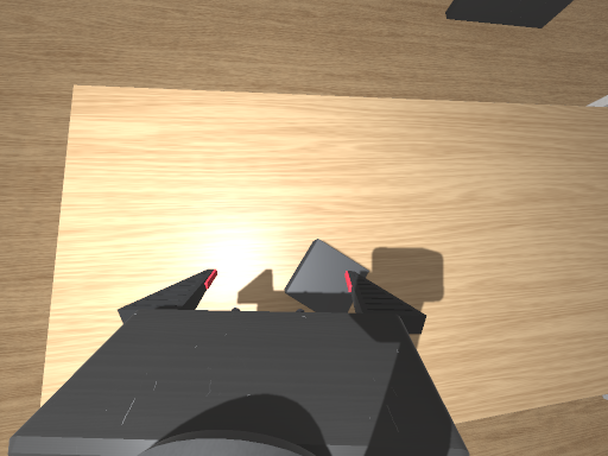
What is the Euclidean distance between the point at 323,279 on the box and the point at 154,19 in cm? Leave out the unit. 195.7
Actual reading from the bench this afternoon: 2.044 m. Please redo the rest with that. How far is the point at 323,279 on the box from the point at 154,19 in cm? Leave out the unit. 204.4
